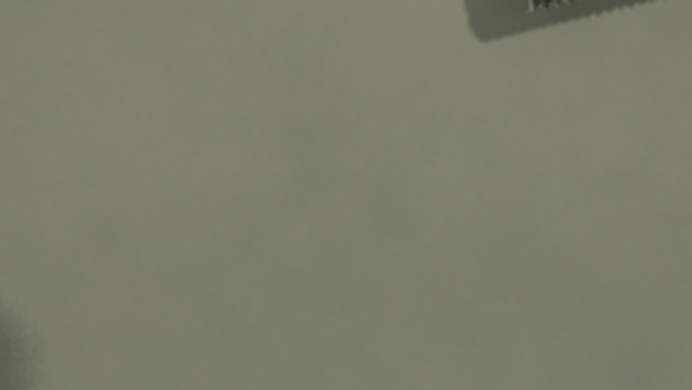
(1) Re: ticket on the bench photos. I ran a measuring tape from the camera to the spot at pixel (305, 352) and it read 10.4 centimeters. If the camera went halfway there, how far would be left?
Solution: 5.2 centimeters
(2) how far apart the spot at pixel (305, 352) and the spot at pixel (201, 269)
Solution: roughly 1.2 centimeters
